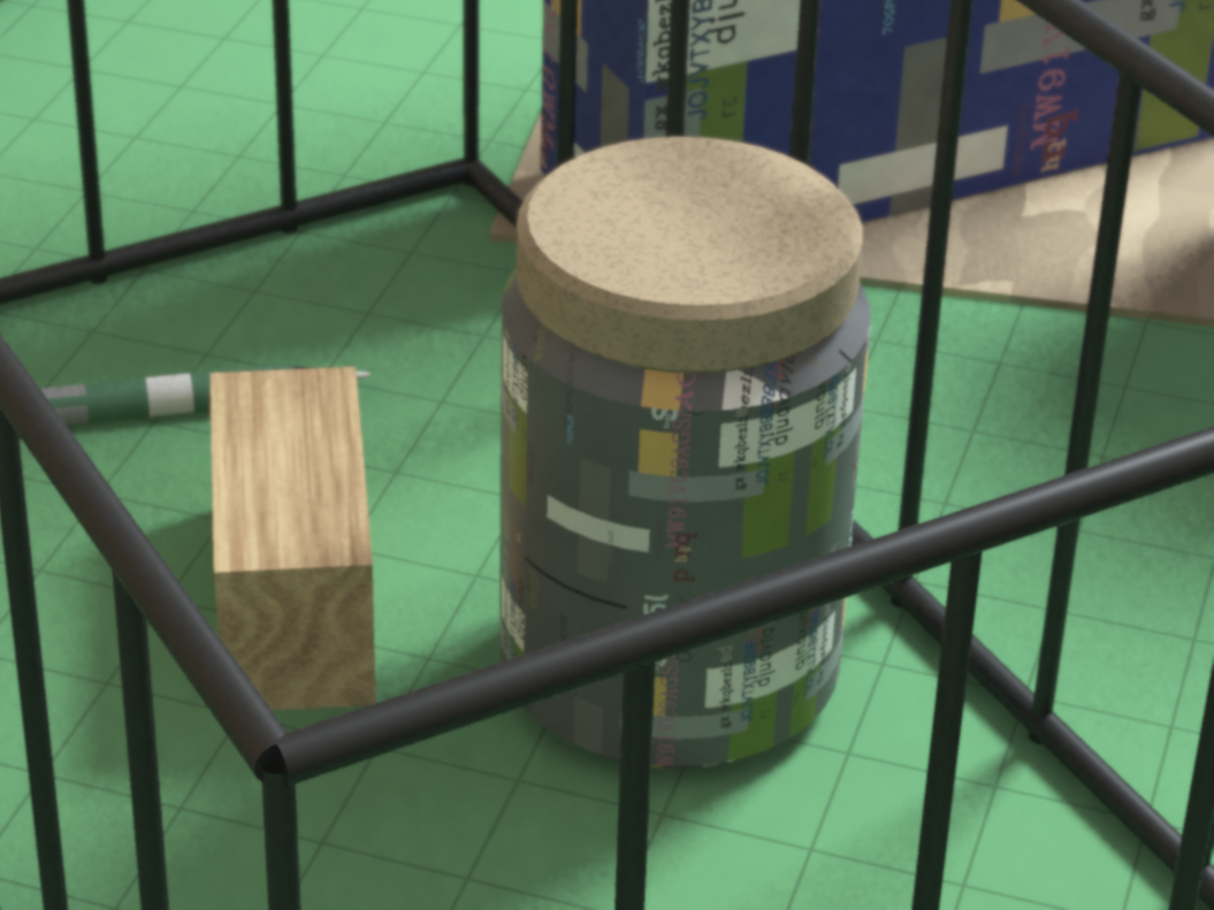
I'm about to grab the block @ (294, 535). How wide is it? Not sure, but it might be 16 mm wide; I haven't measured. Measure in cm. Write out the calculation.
Depth ≈ 62.5 cm
Endpoints: (214, 542), (369, 535)
Size in the image = √((369 - 214)² + (542 - 535)²) = 155 px
Focal length ≈ 3080 px
True size = depth · size in the image / focal length = 62.5 · 155 / 3080 = 3.1 cm
